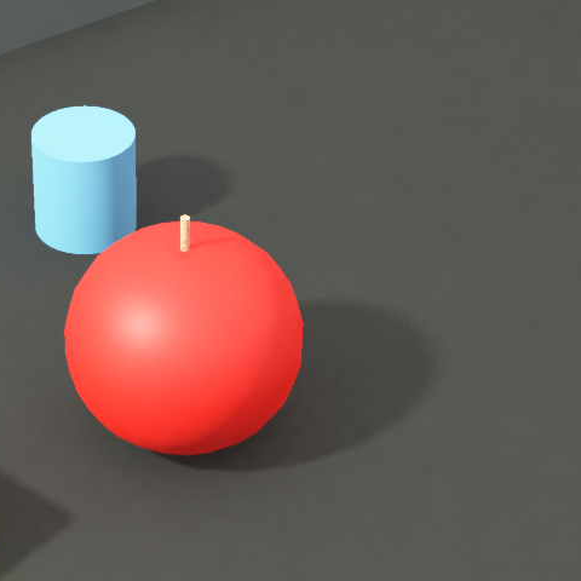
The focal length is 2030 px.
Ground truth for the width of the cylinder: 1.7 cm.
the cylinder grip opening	1.7 cm
